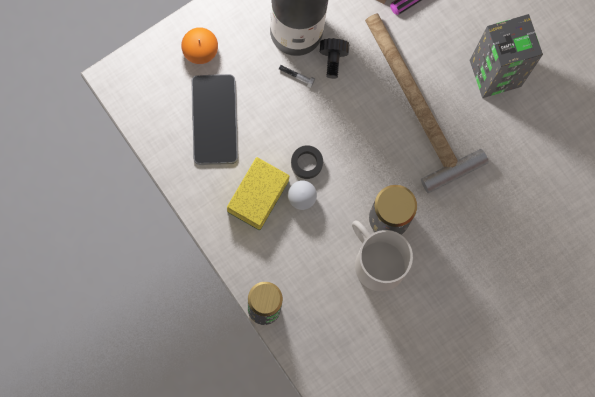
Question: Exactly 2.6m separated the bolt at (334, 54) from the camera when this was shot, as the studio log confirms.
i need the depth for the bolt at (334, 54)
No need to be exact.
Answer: 2.6m

